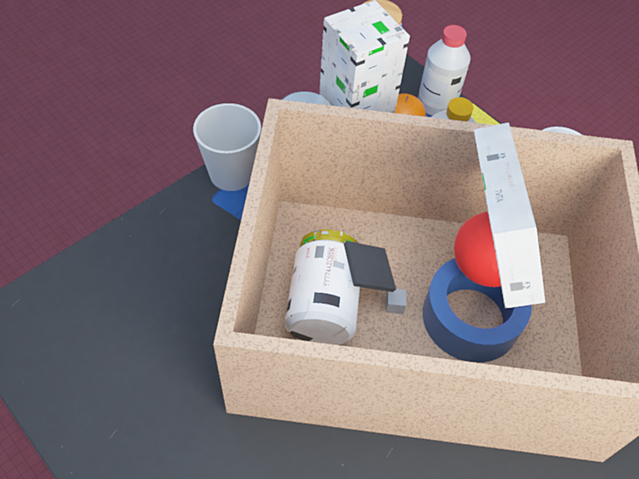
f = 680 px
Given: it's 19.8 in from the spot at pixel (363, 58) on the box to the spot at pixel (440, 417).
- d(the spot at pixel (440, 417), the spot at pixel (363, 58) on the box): 19.8 in
